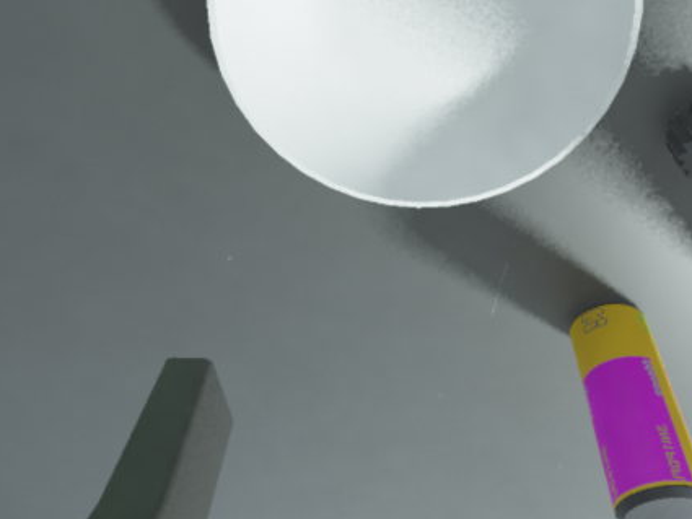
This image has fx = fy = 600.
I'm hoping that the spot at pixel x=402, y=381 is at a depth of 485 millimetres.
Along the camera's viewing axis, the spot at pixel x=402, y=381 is 484 millimetres out.
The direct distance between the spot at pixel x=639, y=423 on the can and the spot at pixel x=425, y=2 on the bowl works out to 259 millimetres.
